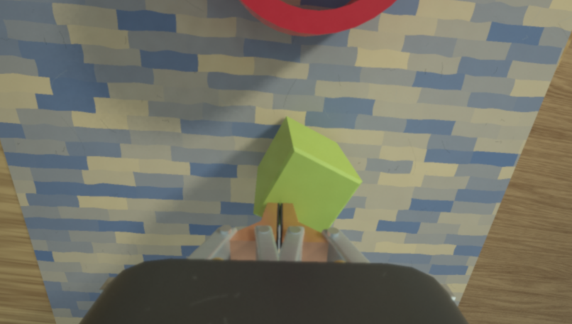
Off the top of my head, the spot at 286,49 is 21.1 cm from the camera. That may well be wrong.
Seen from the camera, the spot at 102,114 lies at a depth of 18 cm.
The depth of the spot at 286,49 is 17.2 cm.
